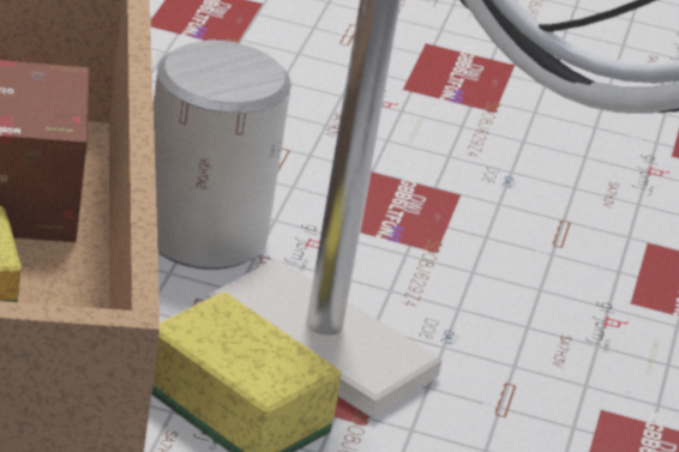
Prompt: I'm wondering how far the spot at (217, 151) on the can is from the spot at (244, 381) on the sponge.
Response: about 15.6 cm

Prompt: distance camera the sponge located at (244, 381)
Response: about 119 cm

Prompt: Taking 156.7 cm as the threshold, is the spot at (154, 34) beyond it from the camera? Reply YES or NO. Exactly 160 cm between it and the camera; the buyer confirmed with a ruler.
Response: YES

